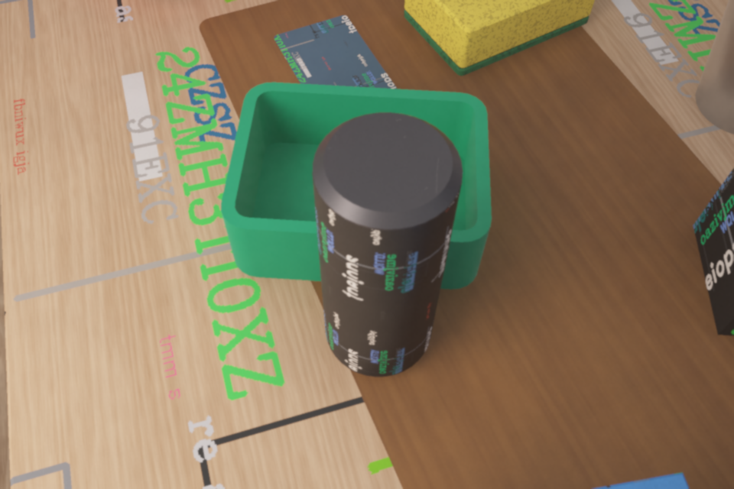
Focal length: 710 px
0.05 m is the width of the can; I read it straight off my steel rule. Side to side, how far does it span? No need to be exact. 0.05 m
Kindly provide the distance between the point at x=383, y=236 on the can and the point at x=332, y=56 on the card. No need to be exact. 0.26 m
